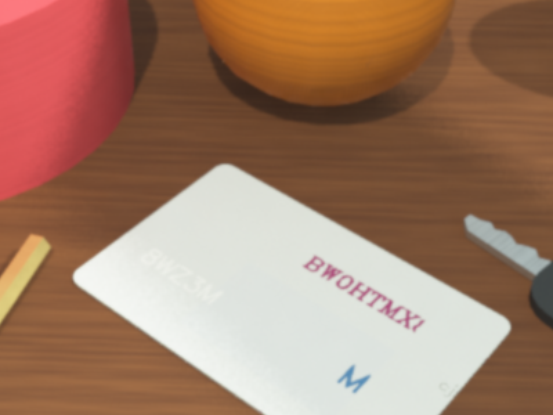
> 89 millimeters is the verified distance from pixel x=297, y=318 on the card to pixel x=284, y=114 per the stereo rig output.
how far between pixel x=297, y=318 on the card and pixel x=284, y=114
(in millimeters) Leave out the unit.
89
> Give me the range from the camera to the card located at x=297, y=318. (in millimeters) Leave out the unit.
264
